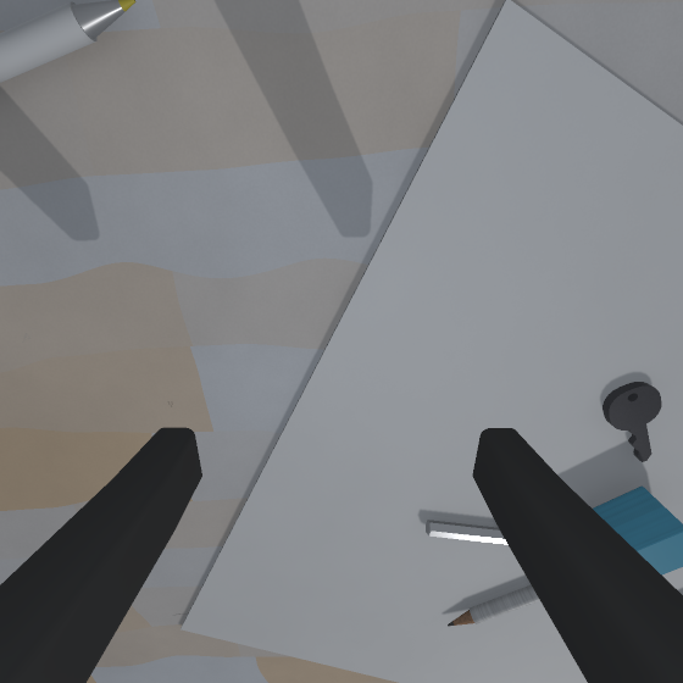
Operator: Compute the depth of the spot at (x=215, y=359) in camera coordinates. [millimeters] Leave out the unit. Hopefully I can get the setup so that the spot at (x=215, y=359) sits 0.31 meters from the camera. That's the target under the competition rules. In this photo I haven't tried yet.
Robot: 134
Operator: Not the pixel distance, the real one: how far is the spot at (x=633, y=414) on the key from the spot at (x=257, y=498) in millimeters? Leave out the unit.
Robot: 165
